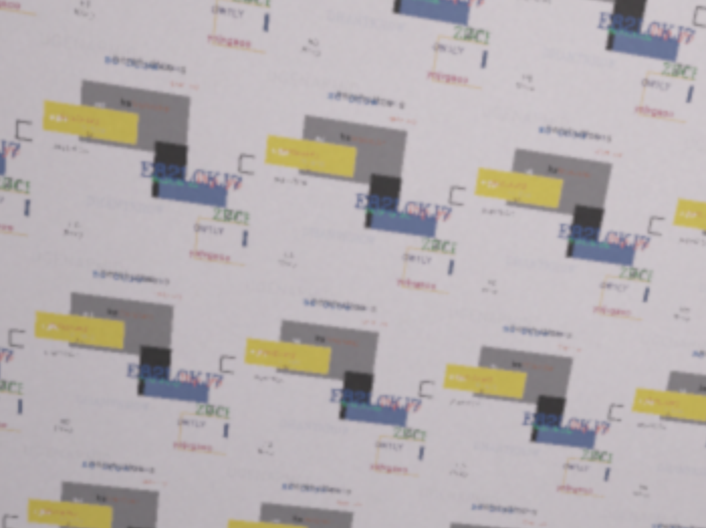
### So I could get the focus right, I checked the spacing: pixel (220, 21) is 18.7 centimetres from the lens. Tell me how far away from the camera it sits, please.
18.7 centimetres

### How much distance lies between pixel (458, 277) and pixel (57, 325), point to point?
9.4 centimetres

